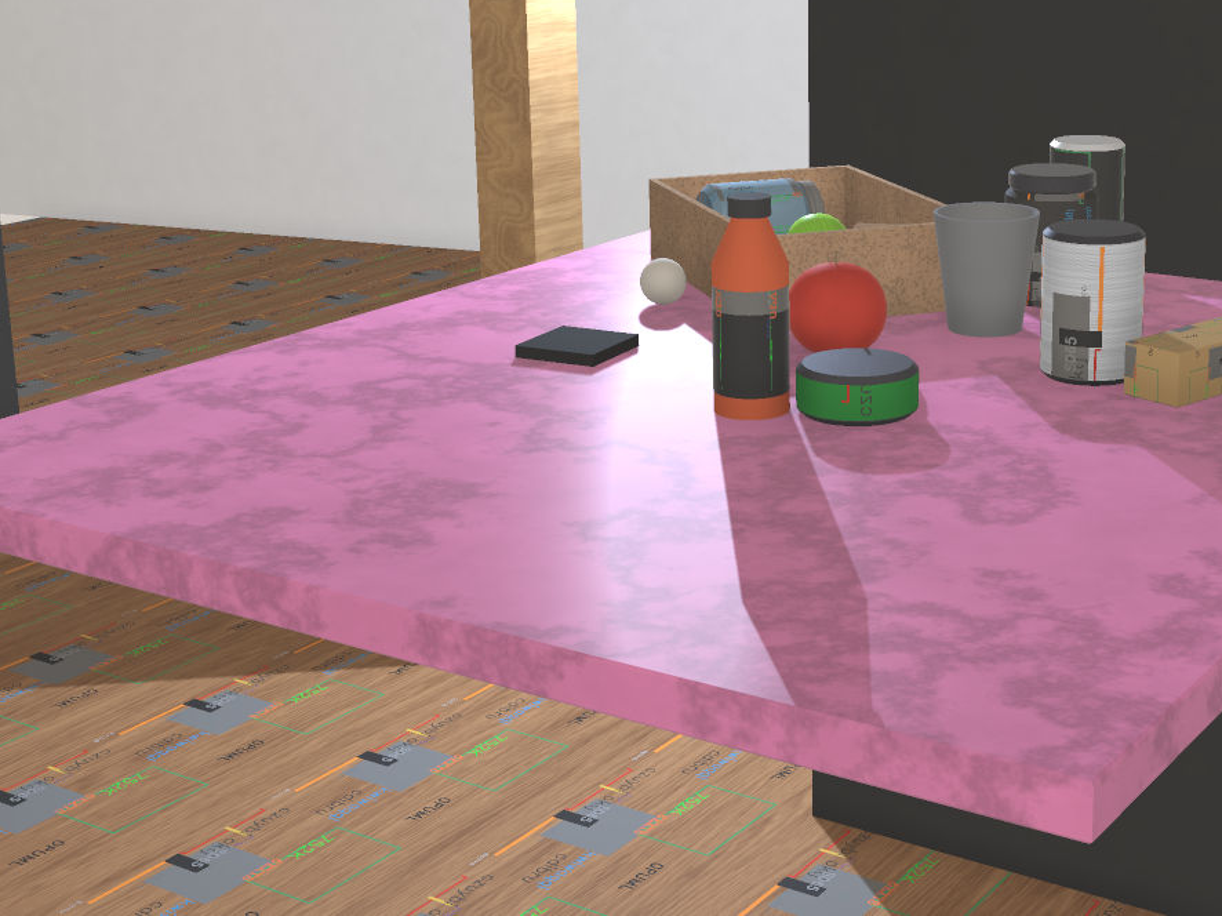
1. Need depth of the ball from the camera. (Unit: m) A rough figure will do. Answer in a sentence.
Seen from the camera, the ball lies at a depth of 1.7 m.
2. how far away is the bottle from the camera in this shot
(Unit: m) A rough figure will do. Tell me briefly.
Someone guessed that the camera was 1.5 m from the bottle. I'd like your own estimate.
The camera is separated from the bottle by 1.4 m.
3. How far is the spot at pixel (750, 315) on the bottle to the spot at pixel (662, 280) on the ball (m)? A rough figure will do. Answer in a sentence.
The spot at pixel (750, 315) on the bottle and the spot at pixel (662, 280) on the ball are 0.3 m apart.
